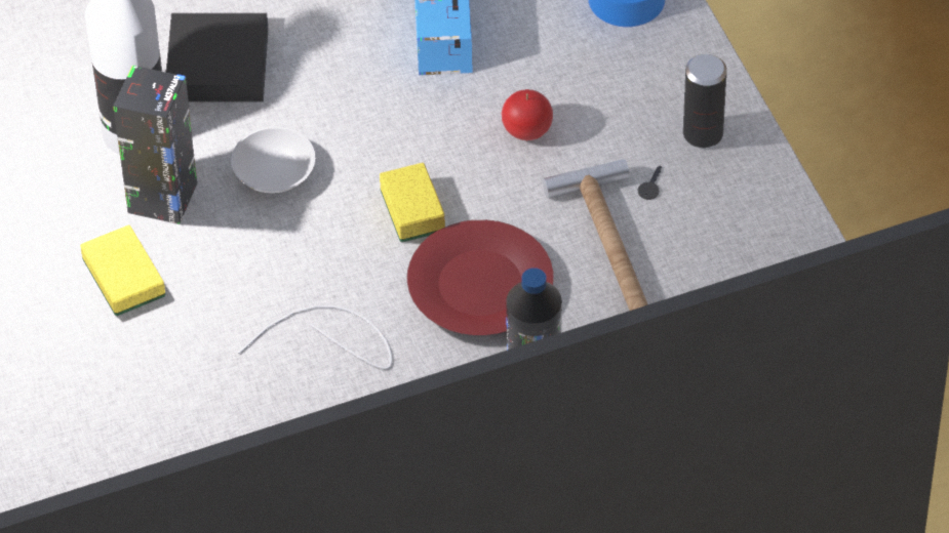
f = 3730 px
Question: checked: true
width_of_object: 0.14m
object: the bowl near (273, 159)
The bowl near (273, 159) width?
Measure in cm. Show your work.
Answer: True size: about 14.0 cm (as stated)
So the width is 14.0 cm.
